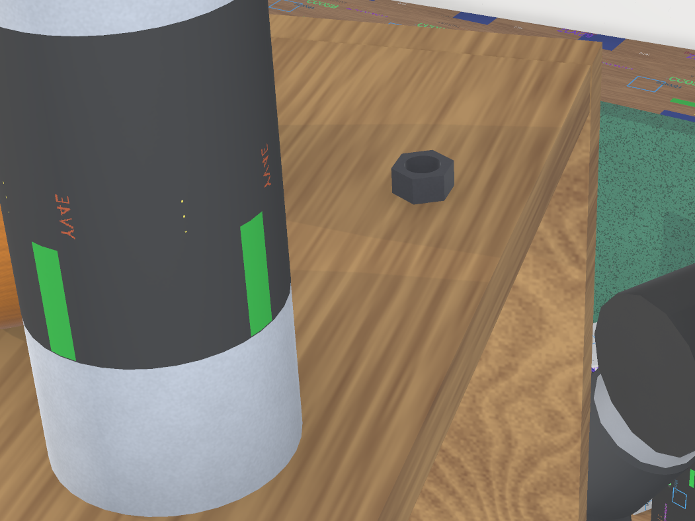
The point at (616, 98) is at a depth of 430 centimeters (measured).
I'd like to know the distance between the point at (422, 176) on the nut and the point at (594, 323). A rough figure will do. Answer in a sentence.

It comes to 102 centimeters.

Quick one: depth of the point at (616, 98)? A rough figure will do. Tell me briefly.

According to the information above, 430 centimeters.

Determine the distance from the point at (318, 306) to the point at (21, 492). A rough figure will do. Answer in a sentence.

It comes to 11 centimeters.

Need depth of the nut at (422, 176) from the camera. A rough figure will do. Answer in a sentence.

The camera is 55 centimeters from the nut at (422, 176).

